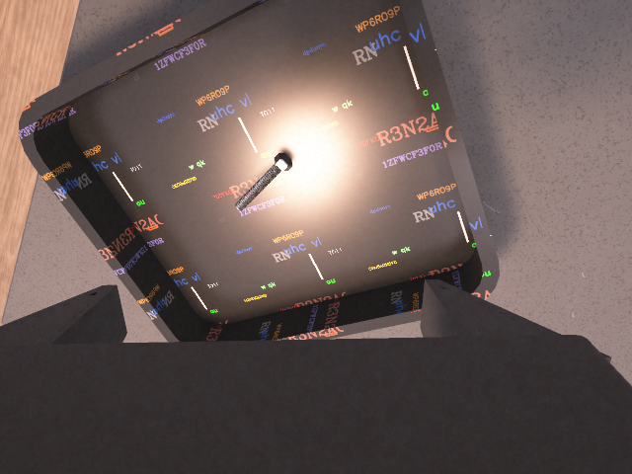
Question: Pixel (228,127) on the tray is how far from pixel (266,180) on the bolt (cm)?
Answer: The distance is about 3 cm.

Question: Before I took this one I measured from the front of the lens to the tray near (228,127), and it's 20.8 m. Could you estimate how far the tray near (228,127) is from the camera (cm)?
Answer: About 20.8 cm, going by the photo. Is 20.8 m a typo?

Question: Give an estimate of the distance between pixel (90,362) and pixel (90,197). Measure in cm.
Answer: Straight line: 17.9 cm.

